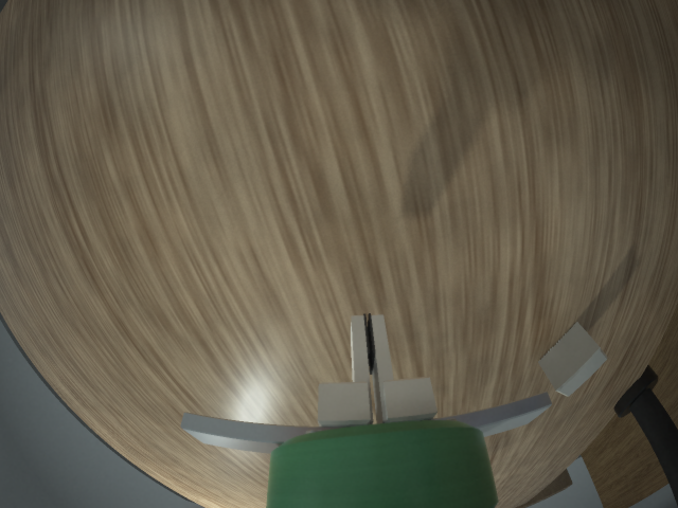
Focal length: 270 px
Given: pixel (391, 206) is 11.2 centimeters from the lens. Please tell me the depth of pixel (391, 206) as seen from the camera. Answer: 11.2 centimeters
